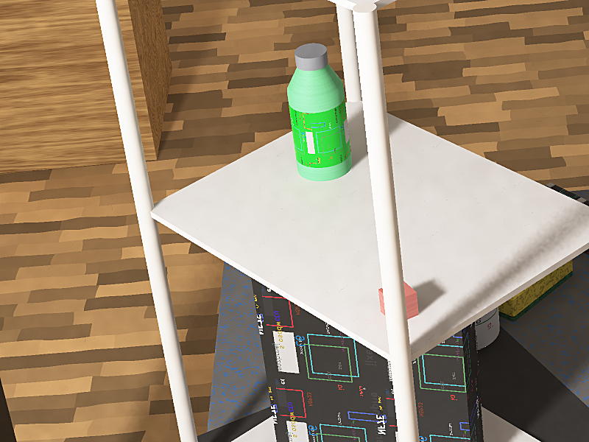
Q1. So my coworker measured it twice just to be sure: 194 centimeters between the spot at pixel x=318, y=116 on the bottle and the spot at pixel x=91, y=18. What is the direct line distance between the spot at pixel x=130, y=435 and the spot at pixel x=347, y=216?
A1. 141 centimeters

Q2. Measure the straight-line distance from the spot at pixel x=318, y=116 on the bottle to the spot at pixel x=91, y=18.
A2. 194 centimeters

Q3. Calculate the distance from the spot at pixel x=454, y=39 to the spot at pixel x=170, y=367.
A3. 234 centimeters

